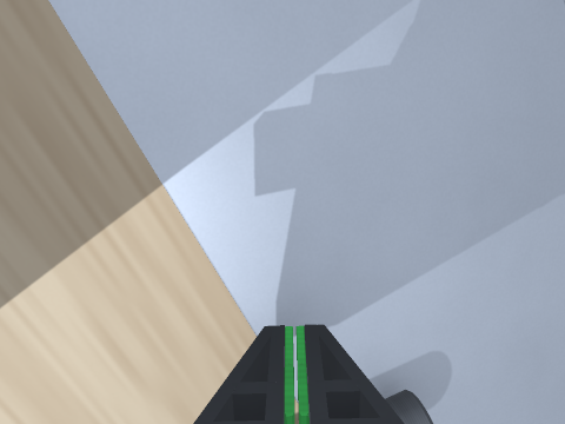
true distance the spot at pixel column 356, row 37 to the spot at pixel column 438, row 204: 4.7 cm
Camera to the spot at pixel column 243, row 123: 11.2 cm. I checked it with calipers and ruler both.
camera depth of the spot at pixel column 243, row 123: 11.2 cm
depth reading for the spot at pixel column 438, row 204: 13.1 cm
